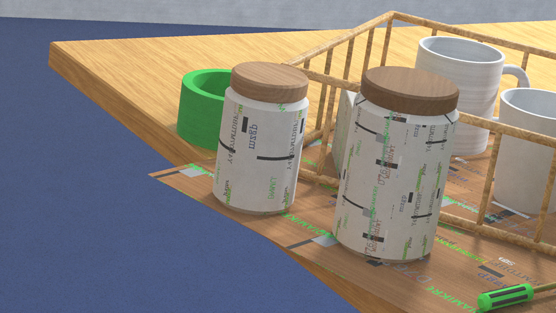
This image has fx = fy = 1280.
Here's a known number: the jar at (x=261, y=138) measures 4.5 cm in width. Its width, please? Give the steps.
Real size ~ 4.5 cm (given)
So the width is 4.5 cm.
